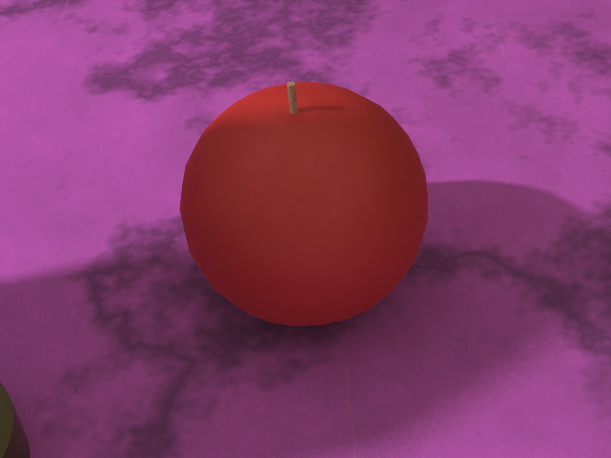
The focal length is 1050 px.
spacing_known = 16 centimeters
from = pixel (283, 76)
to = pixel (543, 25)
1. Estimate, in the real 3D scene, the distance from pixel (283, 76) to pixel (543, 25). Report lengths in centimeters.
16 cm
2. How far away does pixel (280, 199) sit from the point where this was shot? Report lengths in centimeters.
approximately 40.4 cm
